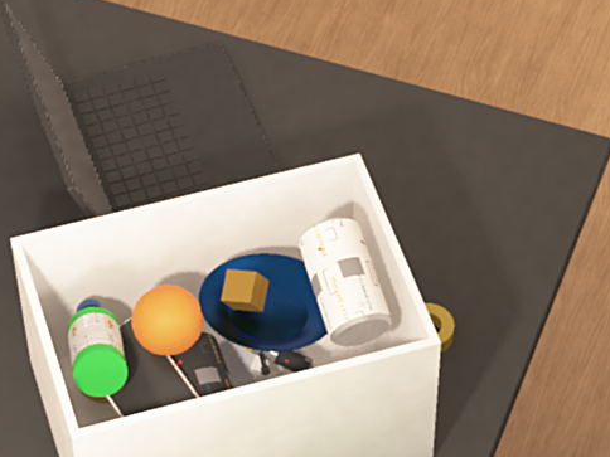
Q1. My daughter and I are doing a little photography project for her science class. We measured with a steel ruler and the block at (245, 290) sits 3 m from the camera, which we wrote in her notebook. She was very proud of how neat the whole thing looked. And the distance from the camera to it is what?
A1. You said it's 3 m.

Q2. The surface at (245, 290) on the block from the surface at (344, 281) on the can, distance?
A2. It comes to 0.13 m.

